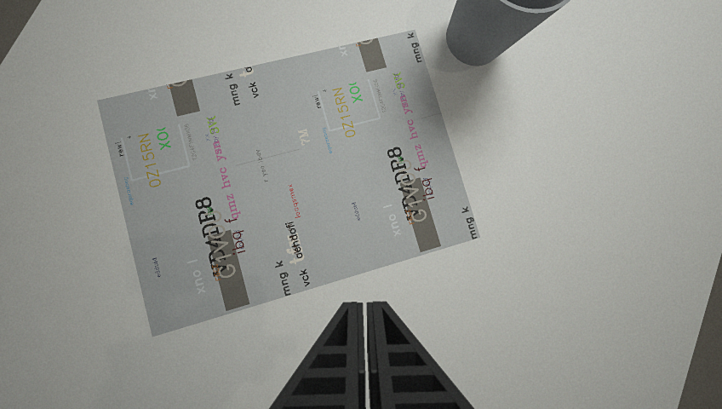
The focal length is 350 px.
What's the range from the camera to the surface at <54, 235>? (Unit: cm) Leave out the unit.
29.3
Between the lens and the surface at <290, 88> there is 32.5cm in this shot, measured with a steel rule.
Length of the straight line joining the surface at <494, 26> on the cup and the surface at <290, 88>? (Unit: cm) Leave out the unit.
17.9
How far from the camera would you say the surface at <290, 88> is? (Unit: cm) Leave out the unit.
32.5
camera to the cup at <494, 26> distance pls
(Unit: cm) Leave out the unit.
27.3
